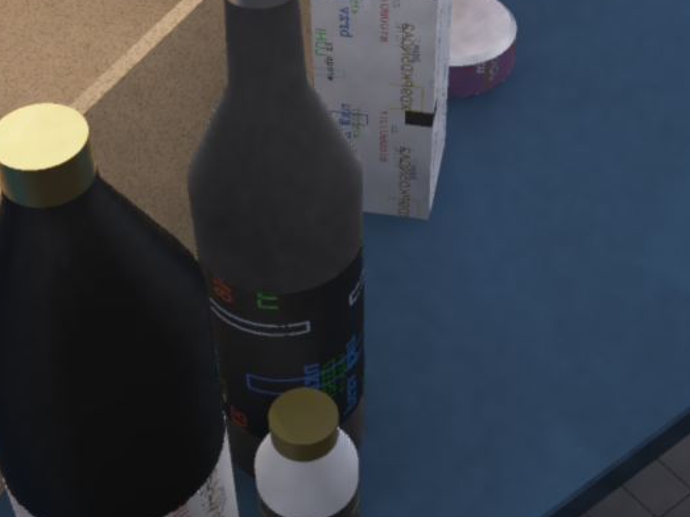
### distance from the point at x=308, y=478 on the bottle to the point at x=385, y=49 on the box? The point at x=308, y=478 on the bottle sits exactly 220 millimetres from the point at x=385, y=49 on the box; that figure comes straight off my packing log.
It's 220 millimetres.

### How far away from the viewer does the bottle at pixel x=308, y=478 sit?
489 millimetres.

